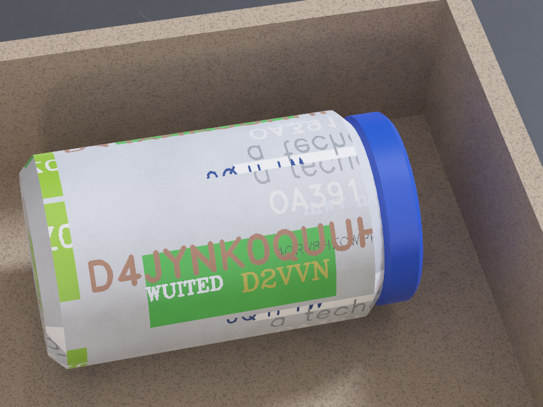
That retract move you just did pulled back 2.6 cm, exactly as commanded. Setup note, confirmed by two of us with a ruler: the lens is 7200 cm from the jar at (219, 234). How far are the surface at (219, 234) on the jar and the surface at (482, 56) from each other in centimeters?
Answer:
13.6 cm.
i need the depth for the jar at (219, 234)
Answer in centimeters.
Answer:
That 7200 cm doesn't fit this picture. I'd estimate 55.5 cm.
